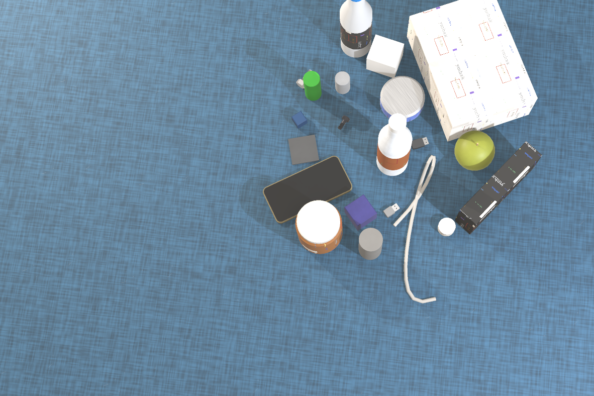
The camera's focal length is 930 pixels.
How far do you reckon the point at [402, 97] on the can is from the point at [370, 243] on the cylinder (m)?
about 0.3 meters

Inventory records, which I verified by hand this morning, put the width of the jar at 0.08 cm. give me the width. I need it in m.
Roughly 0.08 meters. The 0.08 cm figure must have the wrong number or unit.

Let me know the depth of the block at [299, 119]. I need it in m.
about 1.77 meters

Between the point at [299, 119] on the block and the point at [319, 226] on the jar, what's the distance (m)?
about 0.24 meters

